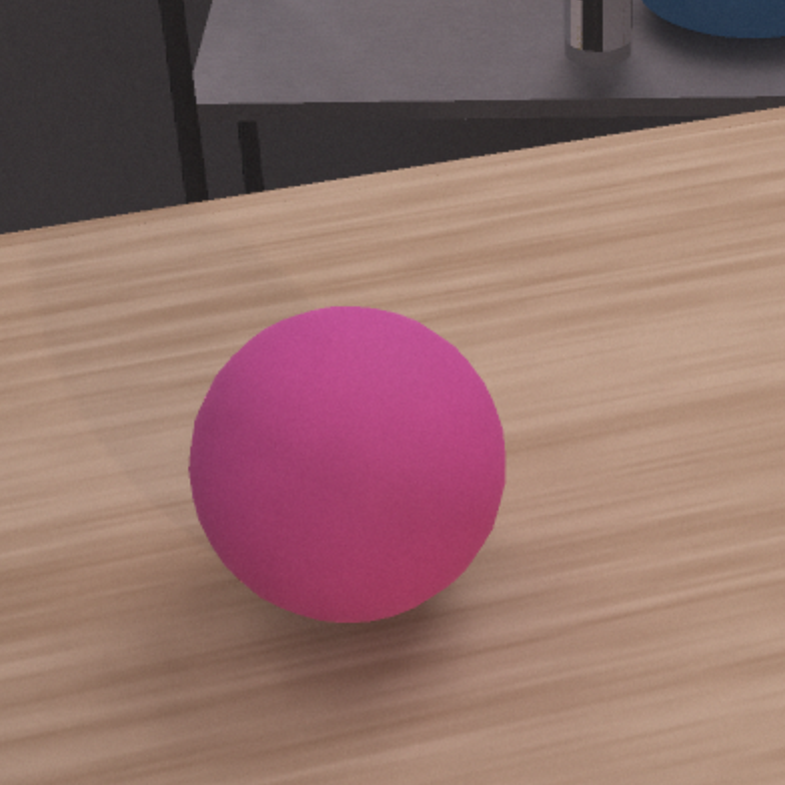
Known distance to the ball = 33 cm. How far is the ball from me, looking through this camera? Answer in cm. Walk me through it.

Distance: about 33.0 cm, as given
So the depth is 33.0 cm.
